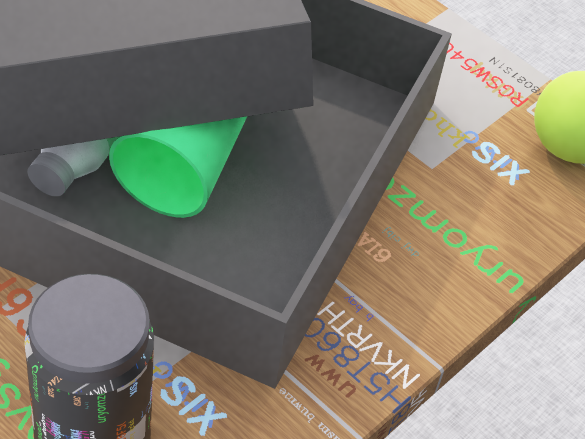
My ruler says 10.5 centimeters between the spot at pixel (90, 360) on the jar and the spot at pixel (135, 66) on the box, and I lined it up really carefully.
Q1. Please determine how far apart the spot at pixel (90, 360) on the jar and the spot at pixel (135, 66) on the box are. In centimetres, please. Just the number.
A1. 10.5

